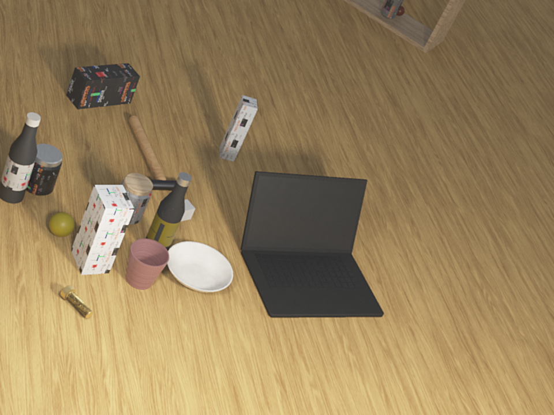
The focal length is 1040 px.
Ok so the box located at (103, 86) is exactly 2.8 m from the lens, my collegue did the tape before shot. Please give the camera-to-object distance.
2.8 m
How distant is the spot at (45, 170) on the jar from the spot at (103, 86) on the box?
0.45 m
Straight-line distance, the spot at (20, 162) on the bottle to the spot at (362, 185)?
0.88 m
